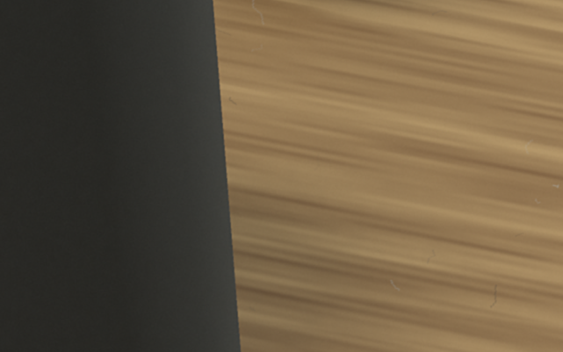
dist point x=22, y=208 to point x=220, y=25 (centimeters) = 39.5
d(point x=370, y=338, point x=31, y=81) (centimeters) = 34.5
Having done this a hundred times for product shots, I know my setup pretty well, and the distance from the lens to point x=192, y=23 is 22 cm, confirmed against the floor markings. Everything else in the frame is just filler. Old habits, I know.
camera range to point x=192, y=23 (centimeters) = 22
